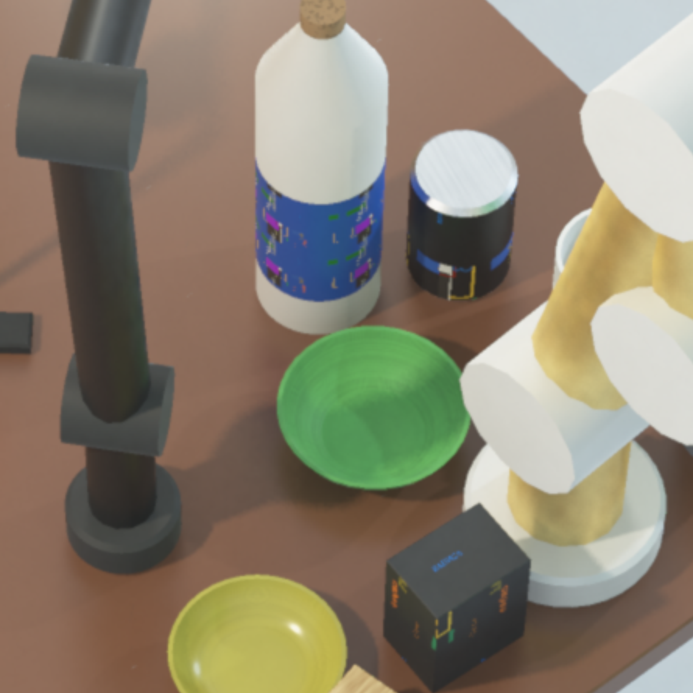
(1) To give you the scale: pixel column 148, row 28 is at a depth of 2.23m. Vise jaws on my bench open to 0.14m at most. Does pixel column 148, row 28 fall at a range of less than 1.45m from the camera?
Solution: no
